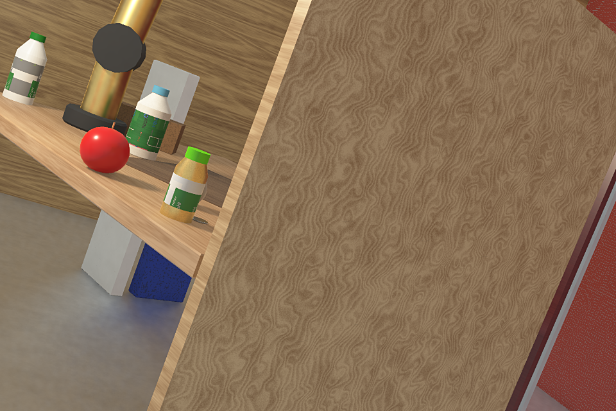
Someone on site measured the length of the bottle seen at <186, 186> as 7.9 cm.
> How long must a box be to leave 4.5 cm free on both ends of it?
16.9 cm
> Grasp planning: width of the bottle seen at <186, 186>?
around 3.5 cm
